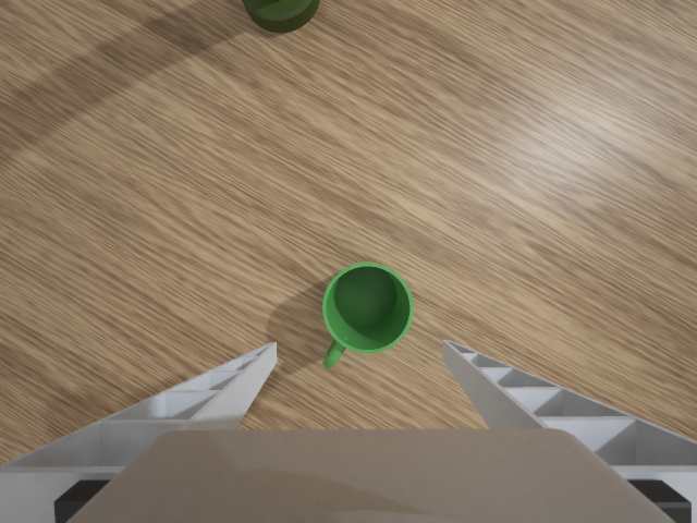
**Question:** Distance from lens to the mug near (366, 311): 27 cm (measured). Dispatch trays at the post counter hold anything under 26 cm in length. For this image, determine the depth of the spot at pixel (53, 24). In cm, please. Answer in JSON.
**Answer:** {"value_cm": 28}

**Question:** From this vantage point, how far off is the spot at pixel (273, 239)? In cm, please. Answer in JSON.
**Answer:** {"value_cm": 28}

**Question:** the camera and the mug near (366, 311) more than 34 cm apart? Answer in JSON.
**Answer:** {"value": false}

